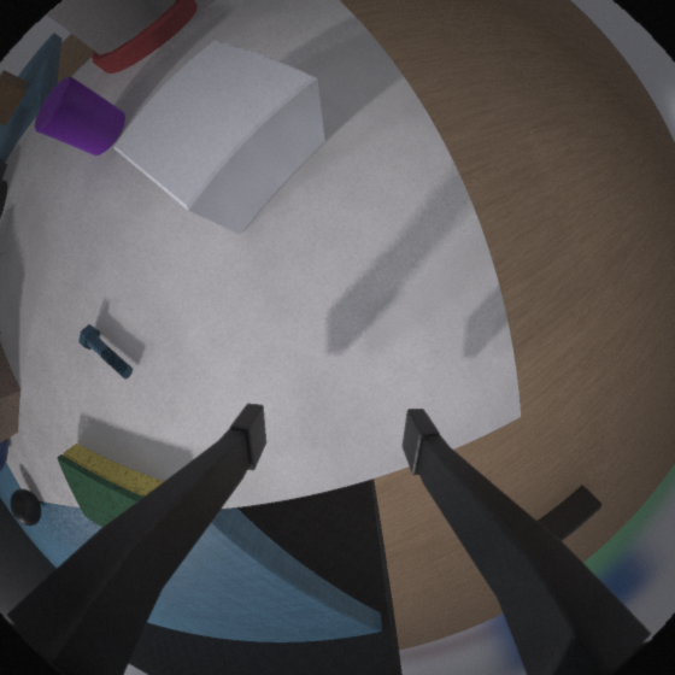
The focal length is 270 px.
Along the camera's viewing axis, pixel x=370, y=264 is 10.7 cm out.
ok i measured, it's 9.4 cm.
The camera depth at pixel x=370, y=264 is 9.4 cm.
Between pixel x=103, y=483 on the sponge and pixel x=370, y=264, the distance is 17.7 cm.
